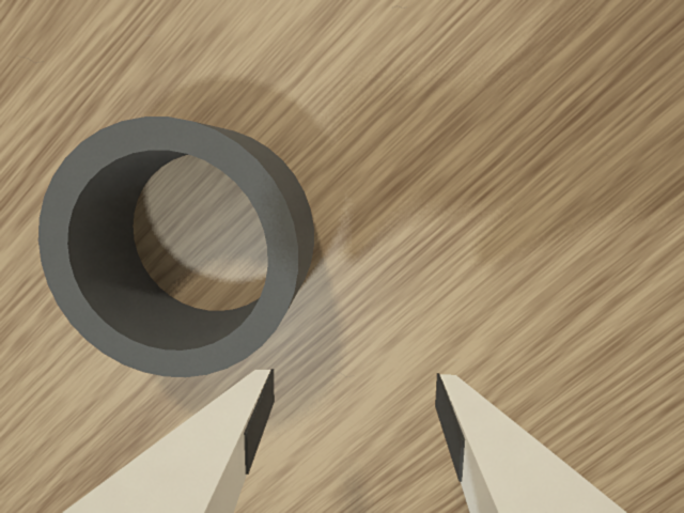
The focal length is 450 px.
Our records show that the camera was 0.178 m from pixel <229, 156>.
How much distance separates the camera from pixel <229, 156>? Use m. 0.178
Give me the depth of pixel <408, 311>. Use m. 0.242
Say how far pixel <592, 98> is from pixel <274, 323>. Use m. 0.182
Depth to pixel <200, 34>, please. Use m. 0.22
